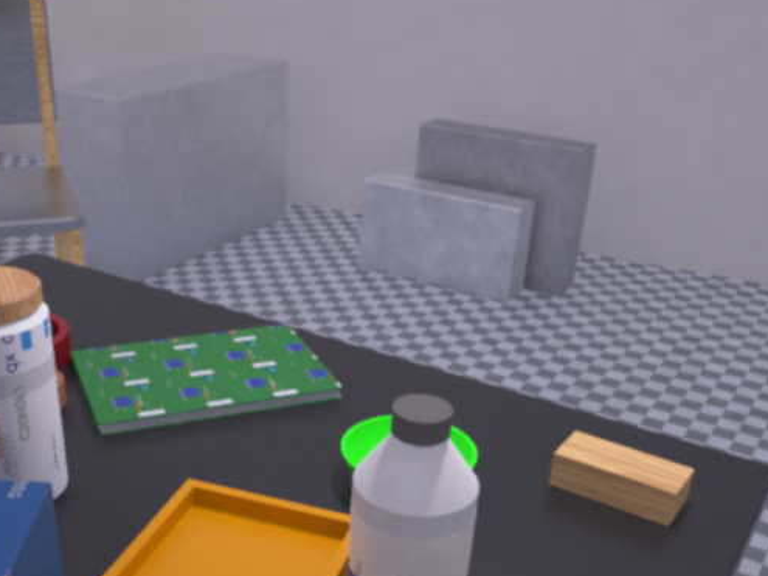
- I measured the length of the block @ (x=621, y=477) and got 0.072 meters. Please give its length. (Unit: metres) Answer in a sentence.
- The span of the block @ (x=621, y=477) along its longest direction is 0.072 meters.
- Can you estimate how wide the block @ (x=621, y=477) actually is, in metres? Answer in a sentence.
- The block @ (x=621, y=477) has a width of 0.034 meters.
